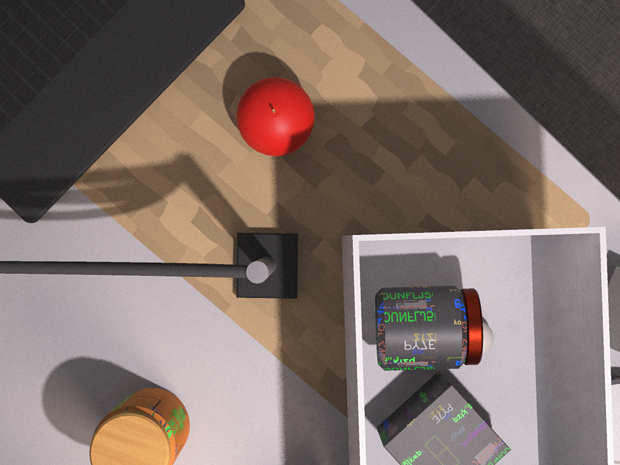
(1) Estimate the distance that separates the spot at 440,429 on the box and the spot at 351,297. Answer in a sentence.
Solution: Measured in 3D, the distance from the spot at 440,429 on the box to the spot at 351,297 is 17.1 cm.
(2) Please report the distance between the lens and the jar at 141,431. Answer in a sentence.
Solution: The range from the camera to the jar at 141,431 is 79.4 cm.
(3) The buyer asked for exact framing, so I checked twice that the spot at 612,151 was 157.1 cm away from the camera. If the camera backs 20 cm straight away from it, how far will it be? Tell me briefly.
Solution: Going by the figure you gave, it's 177.1 cm.
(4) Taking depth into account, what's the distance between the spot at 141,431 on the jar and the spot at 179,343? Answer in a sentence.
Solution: A string stretched from the spot at 141,431 on the jar to the spot at 179,343 would measure 14.1 cm.
